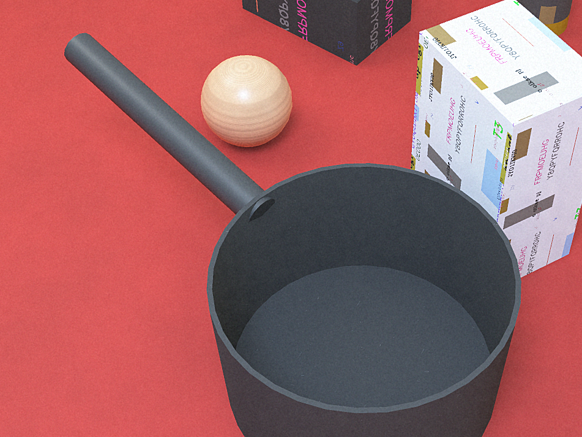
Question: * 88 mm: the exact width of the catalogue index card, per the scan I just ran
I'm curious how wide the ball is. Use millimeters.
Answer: approx. 65 mm

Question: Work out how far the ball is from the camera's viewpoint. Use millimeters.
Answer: approx. 692 mm

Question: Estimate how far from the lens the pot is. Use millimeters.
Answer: approx. 645 mm

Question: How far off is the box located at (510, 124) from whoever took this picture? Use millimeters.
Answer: approx. 537 mm

